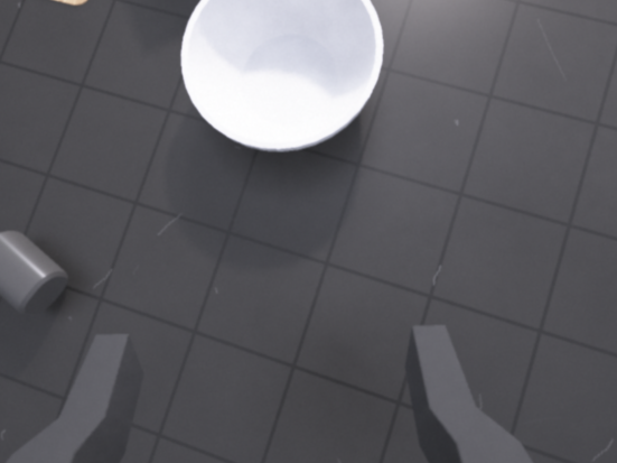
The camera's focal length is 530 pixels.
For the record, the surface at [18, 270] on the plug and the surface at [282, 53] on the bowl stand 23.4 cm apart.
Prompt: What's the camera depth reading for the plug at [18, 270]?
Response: 34.9 cm.

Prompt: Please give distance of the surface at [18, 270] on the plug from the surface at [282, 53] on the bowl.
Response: 23.4 cm.

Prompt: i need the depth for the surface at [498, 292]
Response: 35.2 cm.

